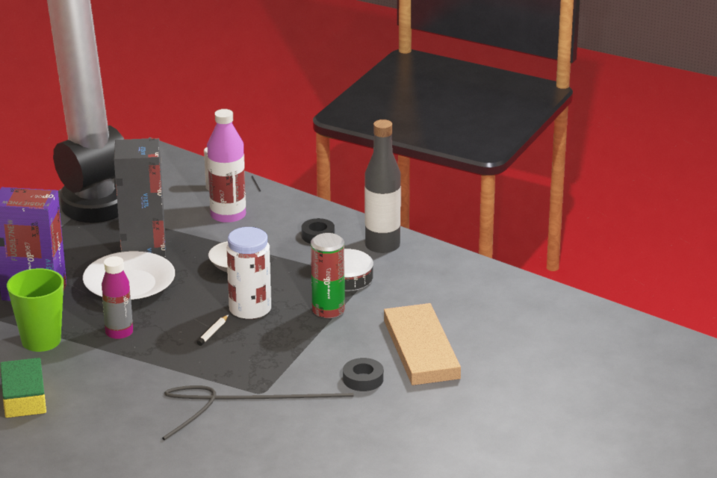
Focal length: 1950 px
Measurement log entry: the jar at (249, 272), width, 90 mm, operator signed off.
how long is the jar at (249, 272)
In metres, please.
It's 0.2 m long.
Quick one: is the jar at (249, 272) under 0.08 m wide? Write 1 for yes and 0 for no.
0
